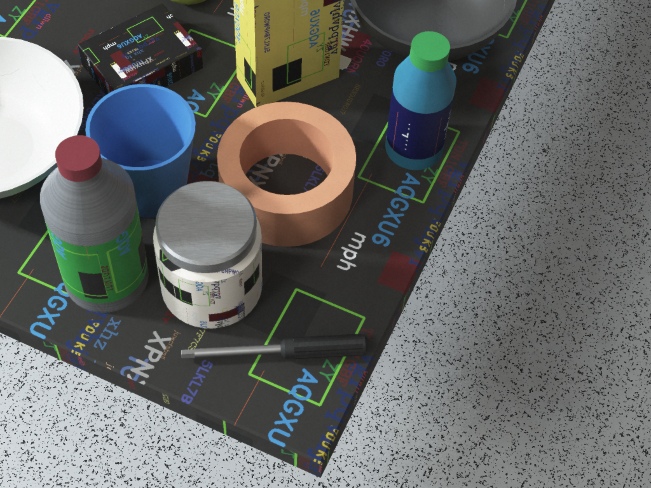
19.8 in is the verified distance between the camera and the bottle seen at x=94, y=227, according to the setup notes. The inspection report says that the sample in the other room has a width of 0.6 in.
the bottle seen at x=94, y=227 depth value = 19.8 in.
